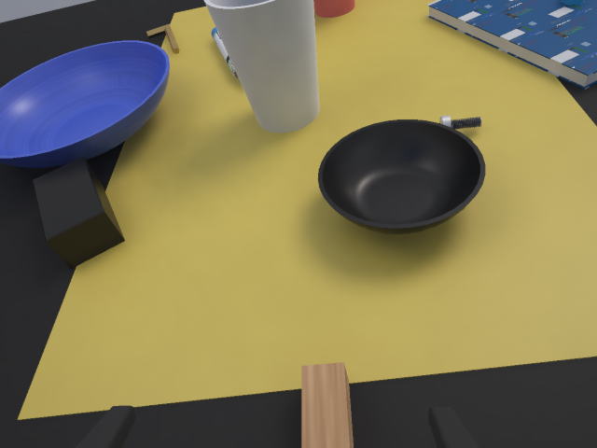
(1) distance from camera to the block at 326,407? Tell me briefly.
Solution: The camera is separated from the block at 326,407 by 20.8 cm.
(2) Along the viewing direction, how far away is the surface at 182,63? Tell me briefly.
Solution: Relative to the camera, the surface at 182,63 sits at a depth of 52.6 cm.
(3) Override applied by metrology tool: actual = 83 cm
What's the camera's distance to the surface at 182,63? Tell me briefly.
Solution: The z-distance from the camera to the surface at 182,63 is 83 cm.
